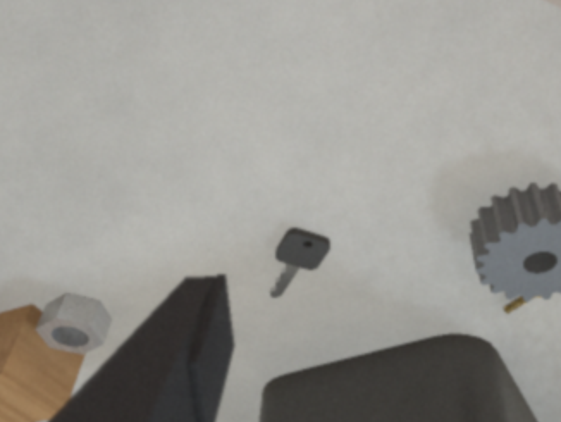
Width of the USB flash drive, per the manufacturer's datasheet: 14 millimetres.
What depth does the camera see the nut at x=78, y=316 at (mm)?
300
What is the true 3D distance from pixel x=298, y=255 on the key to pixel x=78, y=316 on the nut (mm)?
104
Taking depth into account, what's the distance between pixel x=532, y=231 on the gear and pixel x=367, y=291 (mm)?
87
